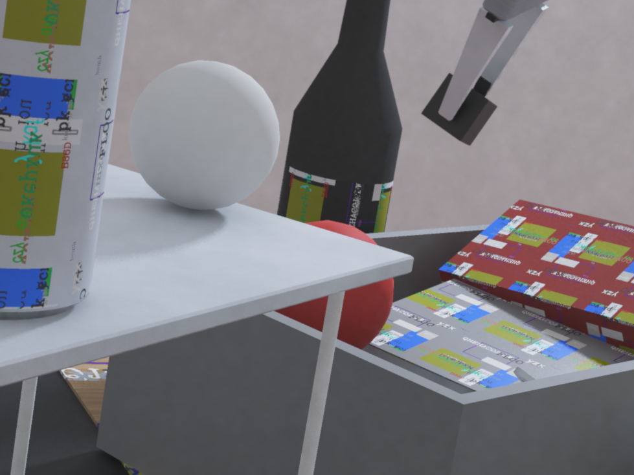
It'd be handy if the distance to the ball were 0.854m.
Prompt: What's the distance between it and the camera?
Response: 0.678m.

